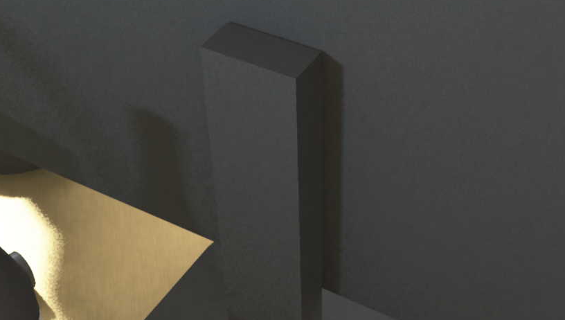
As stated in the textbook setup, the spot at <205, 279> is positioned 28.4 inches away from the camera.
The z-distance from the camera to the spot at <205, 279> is 28.4 inches.
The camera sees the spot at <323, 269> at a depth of 22.8 inches.
